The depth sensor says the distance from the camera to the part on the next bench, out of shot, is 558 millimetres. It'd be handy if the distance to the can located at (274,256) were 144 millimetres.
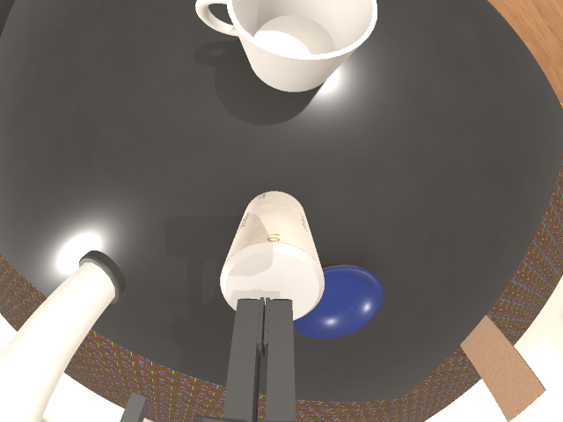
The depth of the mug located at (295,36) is 181 millimetres.
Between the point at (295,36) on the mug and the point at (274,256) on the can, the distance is 206 millimetres.
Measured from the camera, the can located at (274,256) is 125 millimetres away.
